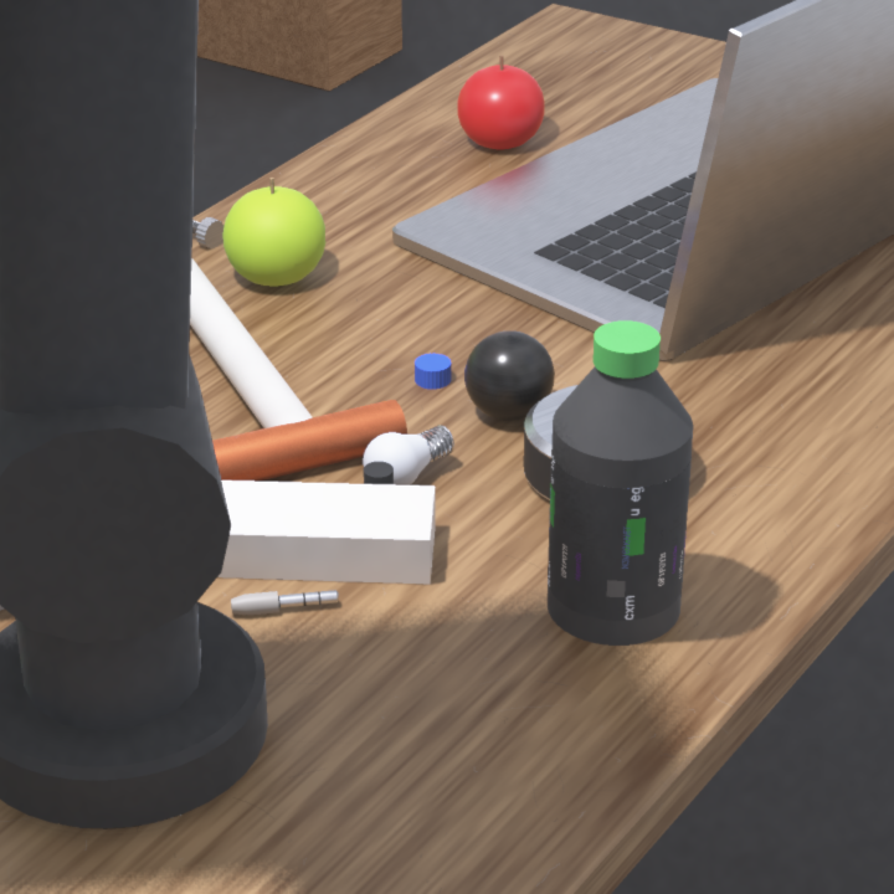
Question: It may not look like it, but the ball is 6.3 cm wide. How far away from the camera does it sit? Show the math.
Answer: Real span = 6.3 cm (given)
Edge pixels: (475, 405), (540, 343)
Span in the image = sqrt((540 - 475)^2 + (405 - 343)^2) = 90 px
Focal length: about 2220 px
Distance = focal length * real span / span in the image = 2220 * 6.3 / 90 = 155.4 cm
